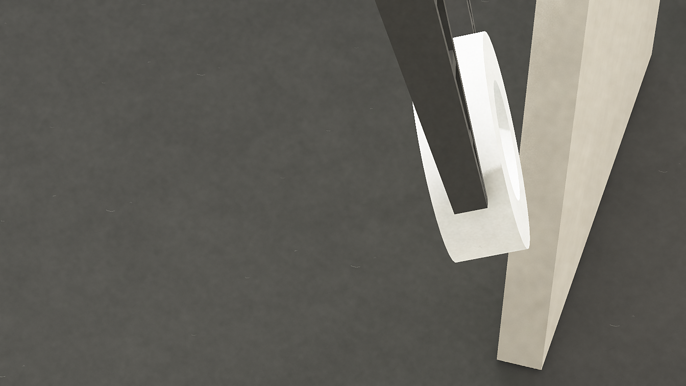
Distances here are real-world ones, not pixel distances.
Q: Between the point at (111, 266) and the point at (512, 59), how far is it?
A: 603 millimeters.
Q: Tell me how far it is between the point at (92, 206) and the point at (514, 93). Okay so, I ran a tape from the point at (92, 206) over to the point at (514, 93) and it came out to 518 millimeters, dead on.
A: 518 millimeters.
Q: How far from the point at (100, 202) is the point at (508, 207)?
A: 1675 millimeters.
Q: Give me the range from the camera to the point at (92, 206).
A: 2134 millimeters.
